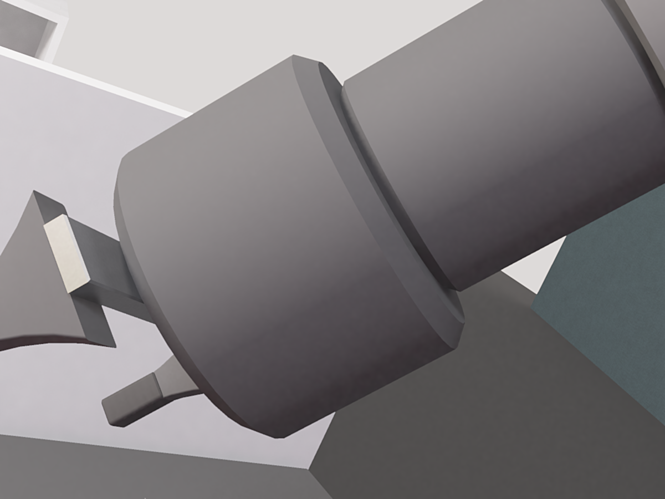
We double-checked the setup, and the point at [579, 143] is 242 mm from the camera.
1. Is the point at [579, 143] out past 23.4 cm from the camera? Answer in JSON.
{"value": true}
